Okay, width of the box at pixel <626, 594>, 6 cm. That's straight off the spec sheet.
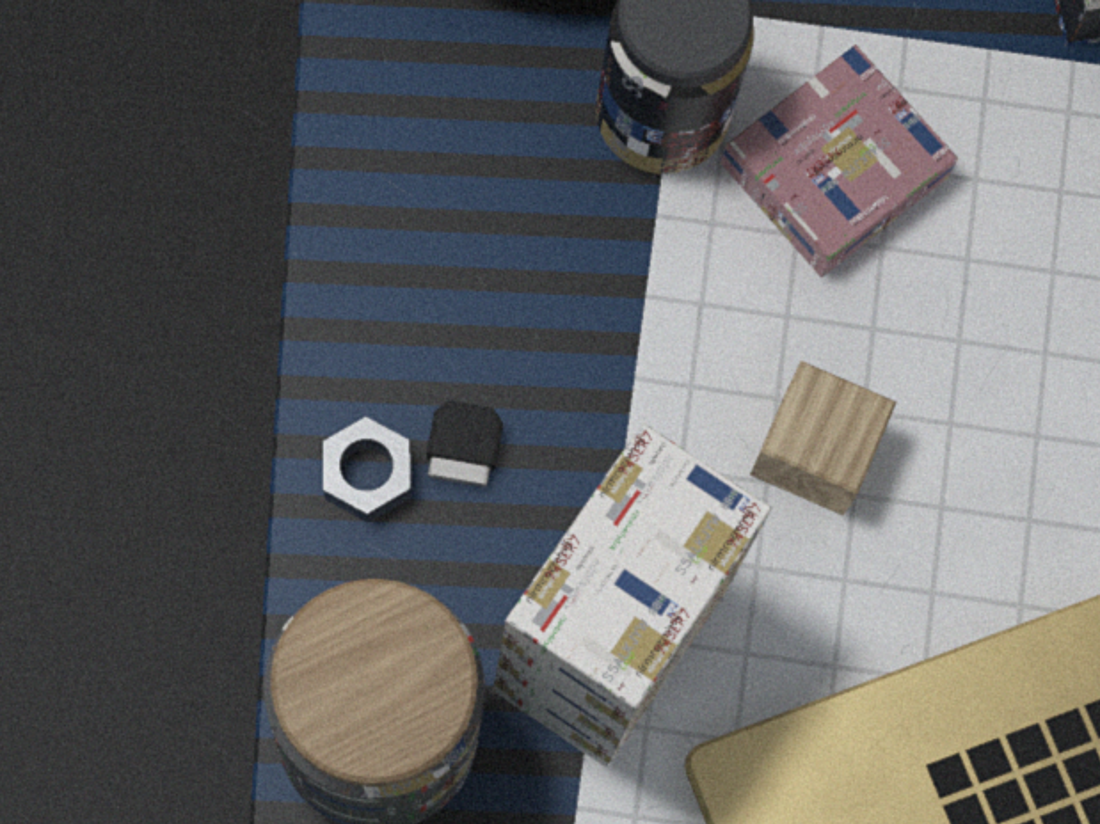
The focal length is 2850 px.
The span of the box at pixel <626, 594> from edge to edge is 6 cm.
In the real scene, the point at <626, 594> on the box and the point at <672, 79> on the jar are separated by 23 cm, point to point.
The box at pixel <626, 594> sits 105 cm from the camera.
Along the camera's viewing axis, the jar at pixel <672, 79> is 115 cm out.
